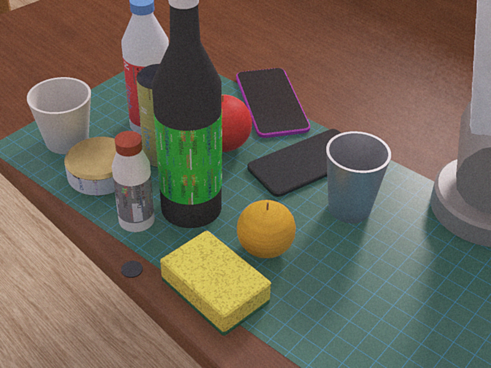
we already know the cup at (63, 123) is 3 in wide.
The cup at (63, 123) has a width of 3 in.
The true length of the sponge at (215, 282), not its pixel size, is 5 in.
